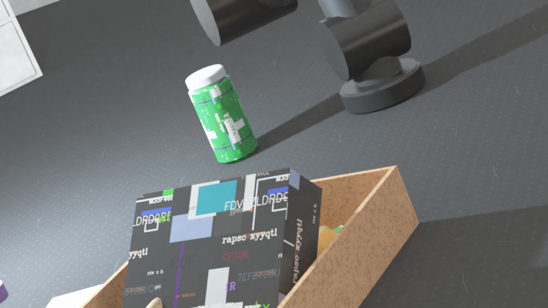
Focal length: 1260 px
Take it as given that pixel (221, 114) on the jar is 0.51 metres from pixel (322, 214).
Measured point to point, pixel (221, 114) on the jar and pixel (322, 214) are 0.51 metres apart.
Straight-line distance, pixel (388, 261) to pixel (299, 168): 0.5 metres.
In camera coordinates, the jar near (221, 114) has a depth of 2.21 metres.
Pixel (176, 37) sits 3.5 metres from the camera.
